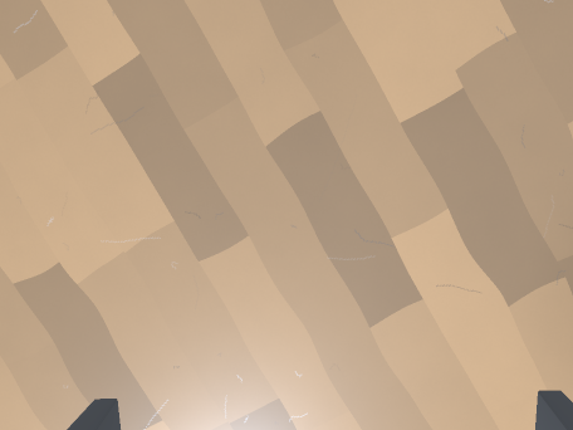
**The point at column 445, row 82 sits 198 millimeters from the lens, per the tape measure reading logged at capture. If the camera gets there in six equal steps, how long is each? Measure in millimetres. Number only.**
33

